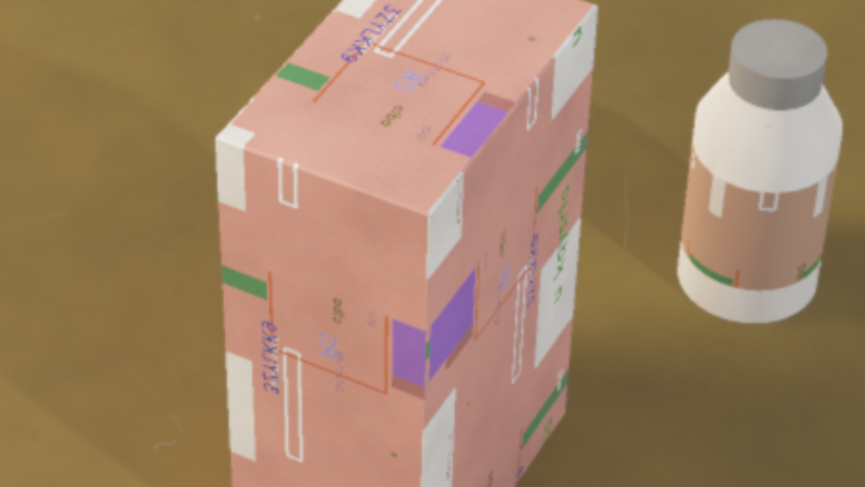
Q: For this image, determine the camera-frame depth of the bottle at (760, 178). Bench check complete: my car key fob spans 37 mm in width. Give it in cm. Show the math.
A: Physical span ≈ 4.6 cm
Edge pixels: (692, 162), (834, 180)
Apparent span = √((834 - 692)² + (180 - 162)²) = 143 px
Focal length ≈ 2580 px
Depth = focal length × physical span / apparent span = 2580 × 4.6 / 143 = 83.0 cm
